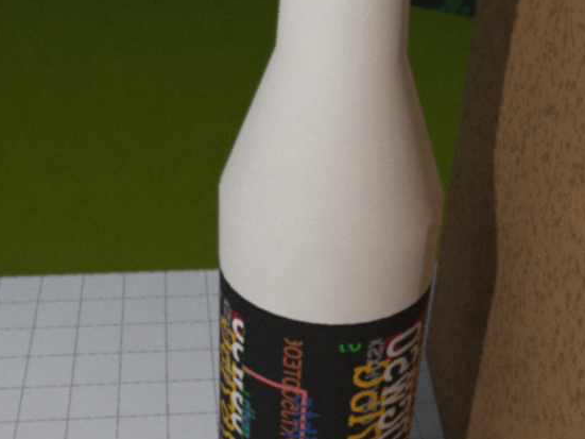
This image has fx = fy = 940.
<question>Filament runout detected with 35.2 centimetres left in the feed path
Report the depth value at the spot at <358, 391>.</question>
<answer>25.4 centimetres.</answer>
